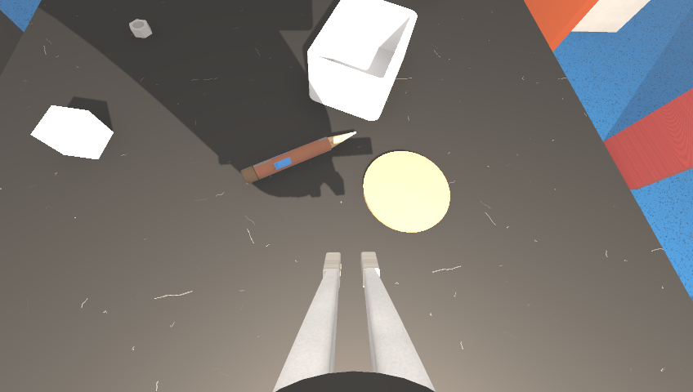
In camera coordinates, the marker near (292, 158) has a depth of 27 cm.
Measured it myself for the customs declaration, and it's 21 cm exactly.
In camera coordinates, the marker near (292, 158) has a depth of 21 cm.
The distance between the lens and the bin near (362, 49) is 28 cm.
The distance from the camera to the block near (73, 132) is 19 cm.
